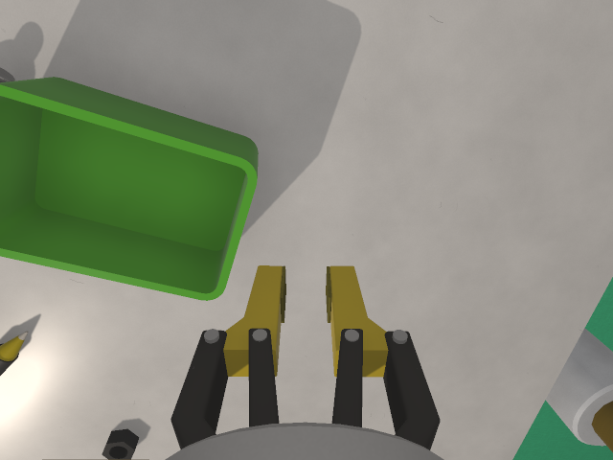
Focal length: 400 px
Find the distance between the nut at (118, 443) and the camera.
around 35.7 centimeters
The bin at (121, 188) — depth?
around 27.6 centimeters
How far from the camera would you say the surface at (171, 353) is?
around 34 centimeters
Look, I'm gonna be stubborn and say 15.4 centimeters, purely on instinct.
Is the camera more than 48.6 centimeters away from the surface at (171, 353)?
nope
